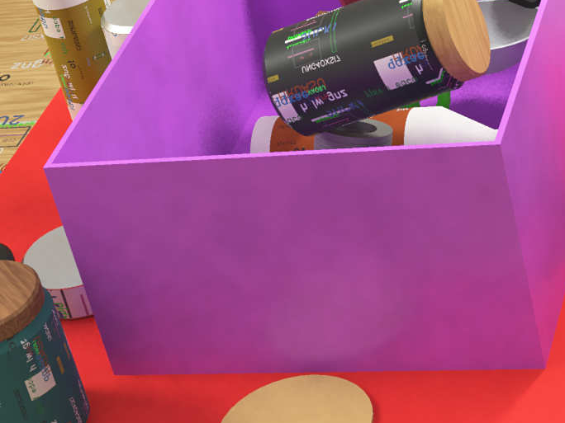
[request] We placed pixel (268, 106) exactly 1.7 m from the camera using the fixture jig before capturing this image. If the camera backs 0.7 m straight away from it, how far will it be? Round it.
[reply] That would be 2.4 m.
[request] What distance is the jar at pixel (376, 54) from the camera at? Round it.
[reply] It's 1.4 m away.
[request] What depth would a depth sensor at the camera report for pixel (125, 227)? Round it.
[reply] 1.4 m from the camera.
